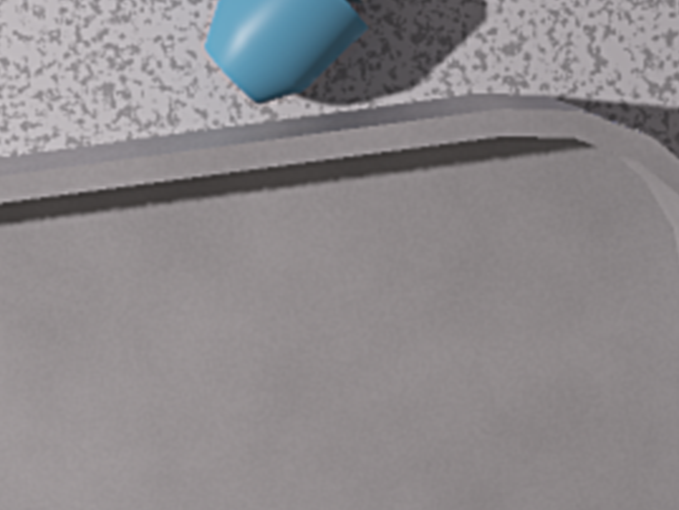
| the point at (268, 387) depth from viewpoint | 0.219 m. |
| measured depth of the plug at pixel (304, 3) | 0.186 m. |
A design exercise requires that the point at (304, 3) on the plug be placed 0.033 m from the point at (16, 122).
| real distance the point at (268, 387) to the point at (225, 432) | 0.013 m. |
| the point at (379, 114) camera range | 0.198 m. |
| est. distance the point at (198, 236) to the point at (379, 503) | 0.065 m. |
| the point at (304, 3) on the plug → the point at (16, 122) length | 0.06 m. |
